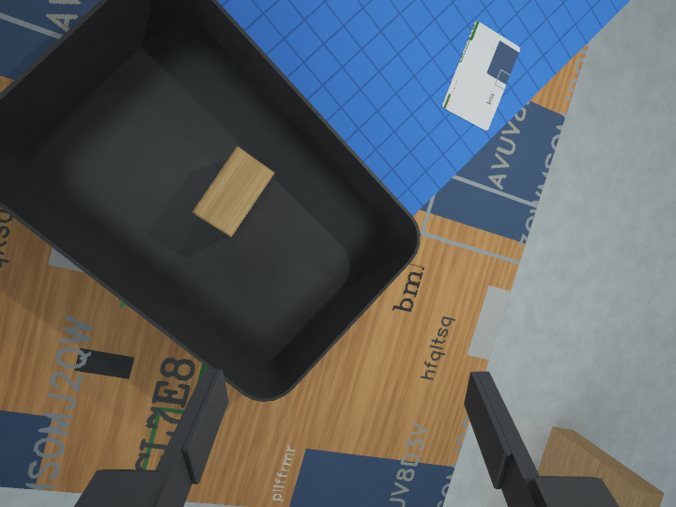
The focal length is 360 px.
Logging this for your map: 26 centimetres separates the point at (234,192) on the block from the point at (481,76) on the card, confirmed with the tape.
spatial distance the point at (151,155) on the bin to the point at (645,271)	193.6 centimetres
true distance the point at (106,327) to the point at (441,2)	40.9 centimetres
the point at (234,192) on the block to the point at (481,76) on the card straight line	26 centimetres
